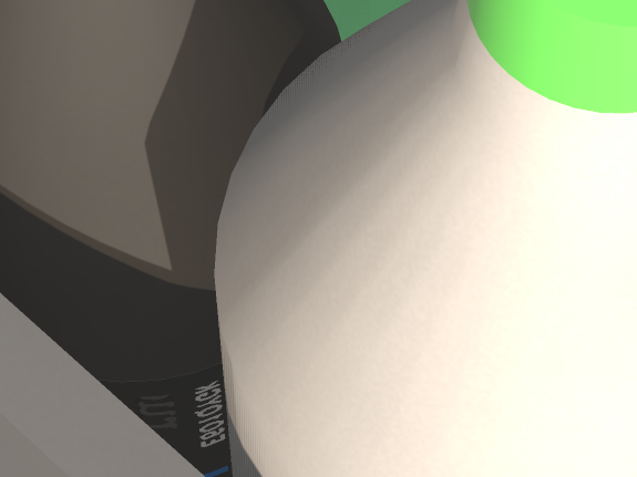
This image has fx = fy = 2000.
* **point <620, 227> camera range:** 21.6 centimetres
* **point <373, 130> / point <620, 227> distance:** 3.3 centimetres
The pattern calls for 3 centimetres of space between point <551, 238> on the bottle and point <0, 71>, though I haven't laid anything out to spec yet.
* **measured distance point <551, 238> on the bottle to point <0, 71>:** 10.8 centimetres
